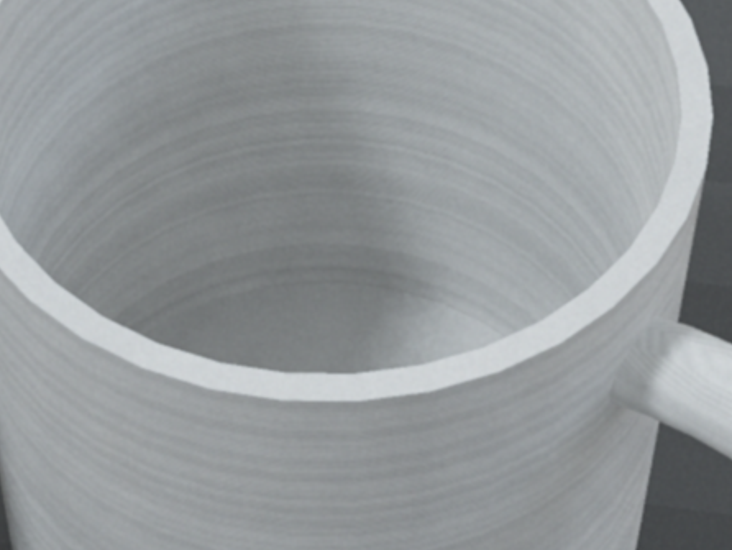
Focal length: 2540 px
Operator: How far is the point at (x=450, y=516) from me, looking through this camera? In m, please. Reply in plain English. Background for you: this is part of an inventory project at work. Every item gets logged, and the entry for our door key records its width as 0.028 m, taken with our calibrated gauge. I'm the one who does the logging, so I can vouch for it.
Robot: 0.25 m or so.
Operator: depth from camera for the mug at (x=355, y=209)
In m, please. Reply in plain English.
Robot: The camera is 0.325 m from the mug at (x=355, y=209).
